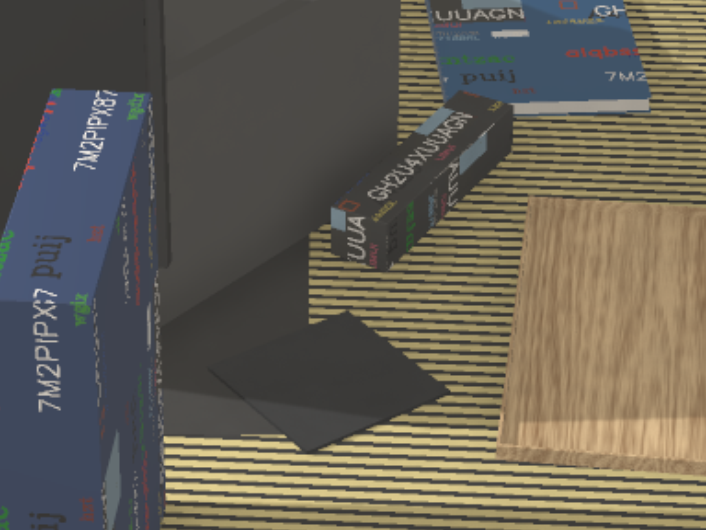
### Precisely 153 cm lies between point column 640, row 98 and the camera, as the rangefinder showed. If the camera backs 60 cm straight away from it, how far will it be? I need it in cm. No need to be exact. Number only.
213

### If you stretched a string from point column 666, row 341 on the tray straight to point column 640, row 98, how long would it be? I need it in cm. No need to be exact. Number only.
21

